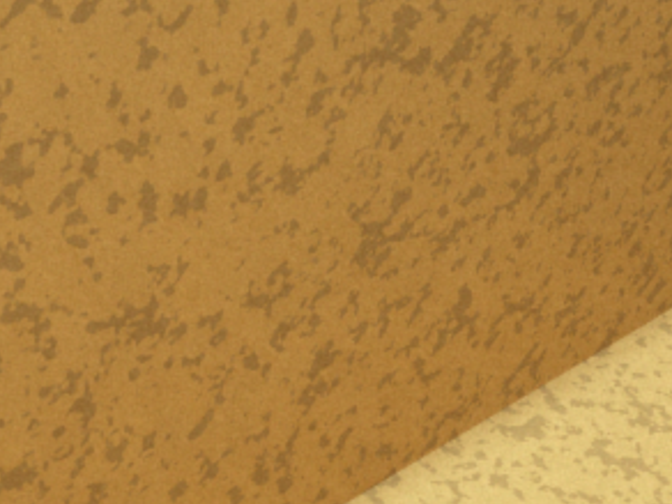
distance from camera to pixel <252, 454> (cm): 21.5
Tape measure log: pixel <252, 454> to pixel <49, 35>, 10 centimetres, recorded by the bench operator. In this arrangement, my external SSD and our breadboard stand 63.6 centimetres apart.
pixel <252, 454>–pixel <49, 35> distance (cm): 10
